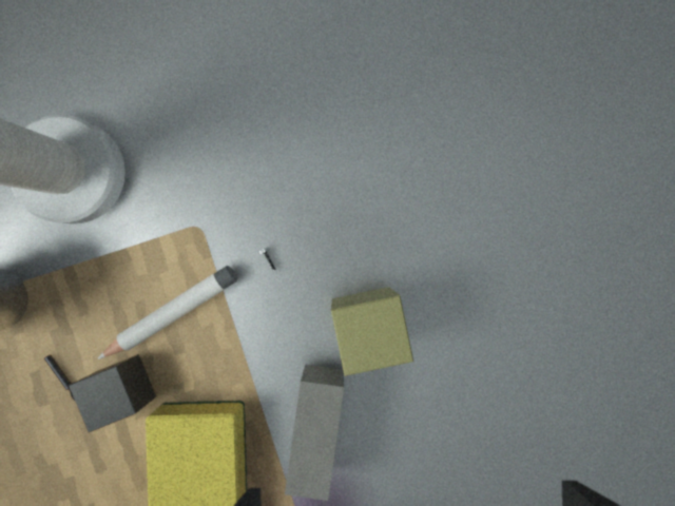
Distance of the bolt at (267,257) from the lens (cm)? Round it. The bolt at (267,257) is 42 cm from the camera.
42
